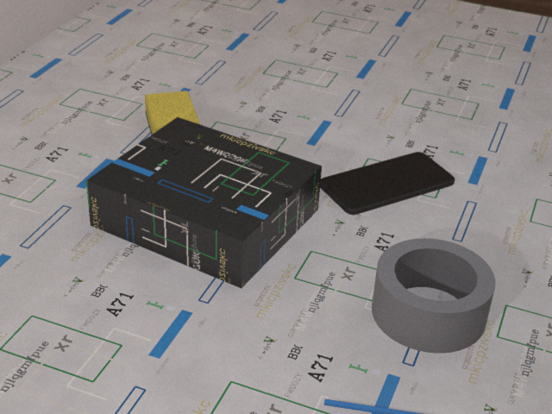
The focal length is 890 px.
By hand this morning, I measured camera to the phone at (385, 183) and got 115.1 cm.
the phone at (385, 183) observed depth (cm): 115.1
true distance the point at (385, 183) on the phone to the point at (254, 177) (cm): 19.9
